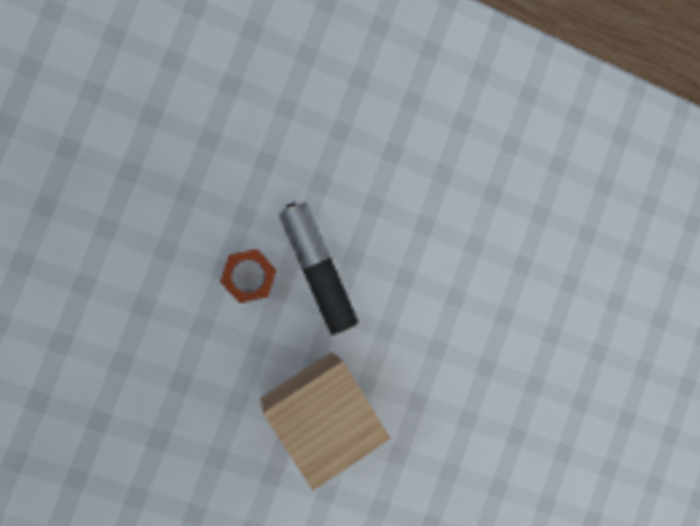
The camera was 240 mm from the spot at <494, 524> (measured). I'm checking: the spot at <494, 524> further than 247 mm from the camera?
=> No
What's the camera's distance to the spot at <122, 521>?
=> ~223 mm
